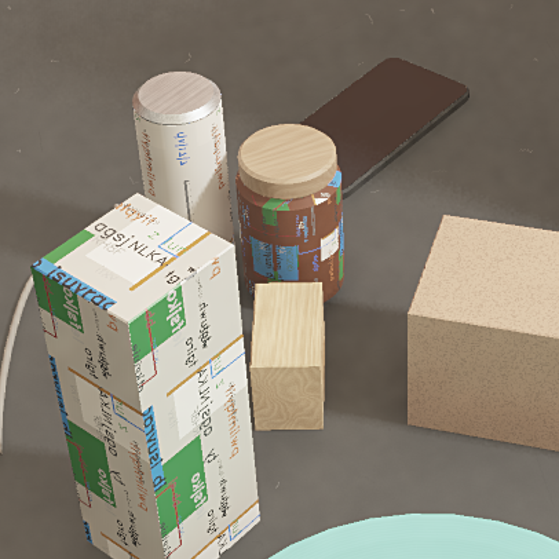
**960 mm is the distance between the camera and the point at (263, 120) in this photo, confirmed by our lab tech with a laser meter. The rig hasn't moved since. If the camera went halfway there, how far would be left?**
480 mm

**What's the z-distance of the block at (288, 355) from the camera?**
roughly 744 mm

